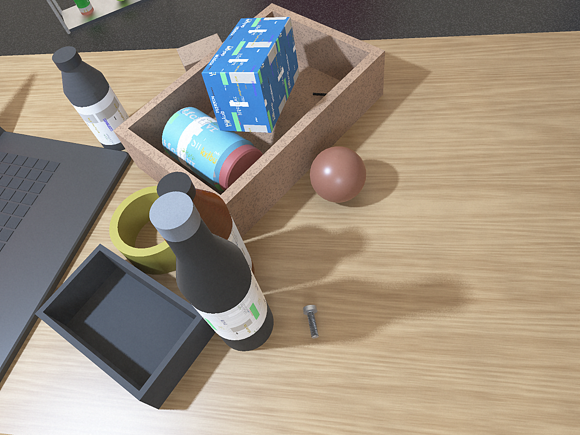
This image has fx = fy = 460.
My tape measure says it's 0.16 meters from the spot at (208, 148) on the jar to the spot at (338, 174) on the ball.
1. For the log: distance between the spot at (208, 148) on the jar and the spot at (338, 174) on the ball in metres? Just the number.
0.16
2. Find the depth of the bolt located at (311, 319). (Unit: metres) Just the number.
0.485
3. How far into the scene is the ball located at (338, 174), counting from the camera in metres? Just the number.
0.518
